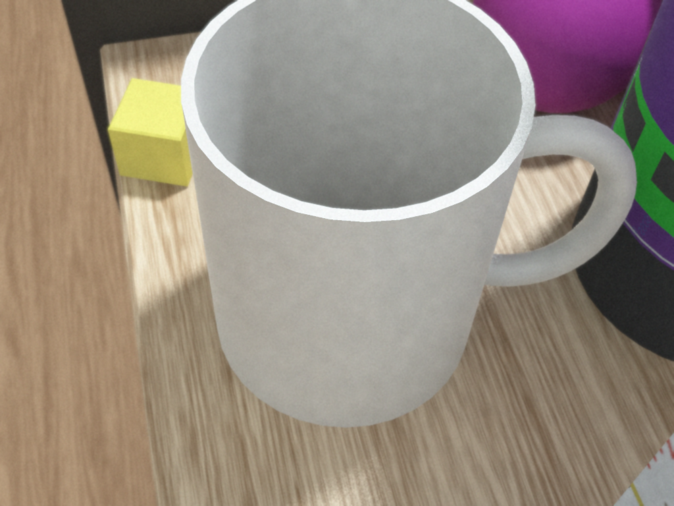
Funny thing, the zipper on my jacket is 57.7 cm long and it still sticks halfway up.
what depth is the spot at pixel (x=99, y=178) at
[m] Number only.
1.232
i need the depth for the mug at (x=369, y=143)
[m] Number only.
0.277
